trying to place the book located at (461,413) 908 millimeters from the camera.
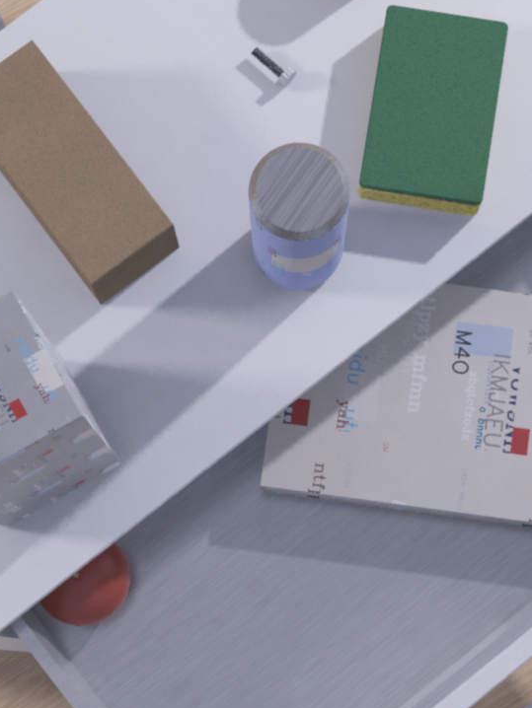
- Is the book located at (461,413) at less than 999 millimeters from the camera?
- no
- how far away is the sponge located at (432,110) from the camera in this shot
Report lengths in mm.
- approximately 1092 millimeters
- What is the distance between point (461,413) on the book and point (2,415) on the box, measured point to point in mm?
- approximately 378 millimeters
